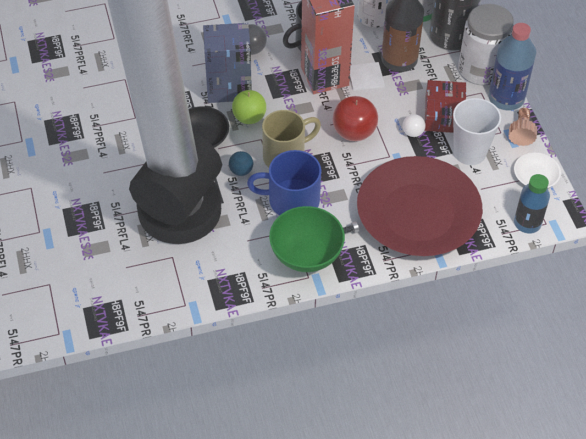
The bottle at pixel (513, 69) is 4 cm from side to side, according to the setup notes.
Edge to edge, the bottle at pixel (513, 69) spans 4 cm.
